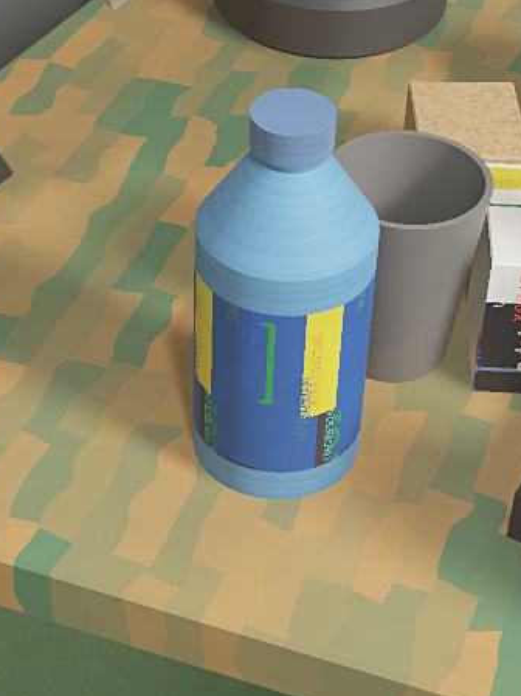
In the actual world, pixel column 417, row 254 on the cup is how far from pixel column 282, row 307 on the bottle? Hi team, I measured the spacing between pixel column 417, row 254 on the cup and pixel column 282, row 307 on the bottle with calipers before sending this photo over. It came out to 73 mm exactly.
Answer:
73 mm
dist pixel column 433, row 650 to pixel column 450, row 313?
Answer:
133 mm
